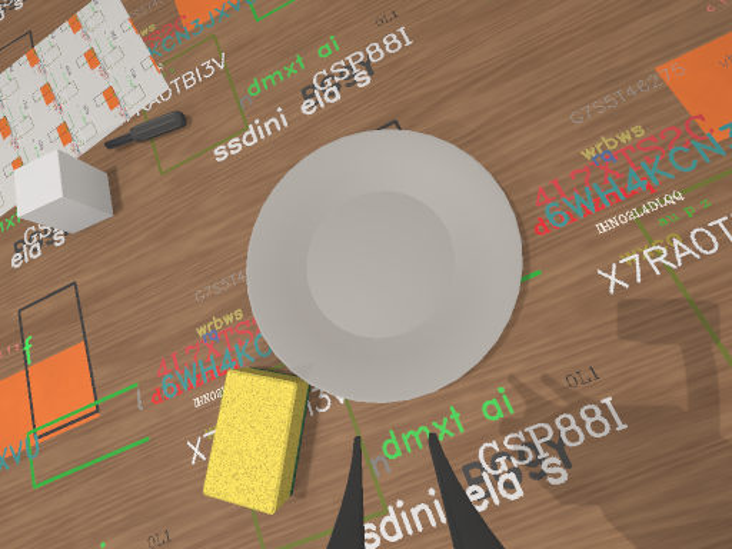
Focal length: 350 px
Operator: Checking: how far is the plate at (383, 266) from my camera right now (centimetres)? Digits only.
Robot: 31.6
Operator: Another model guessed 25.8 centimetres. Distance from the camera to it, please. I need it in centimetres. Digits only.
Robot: 31.6
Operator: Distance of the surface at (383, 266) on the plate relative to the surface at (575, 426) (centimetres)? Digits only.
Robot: 19.6
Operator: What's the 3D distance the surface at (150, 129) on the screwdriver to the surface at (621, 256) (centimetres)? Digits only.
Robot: 48.2
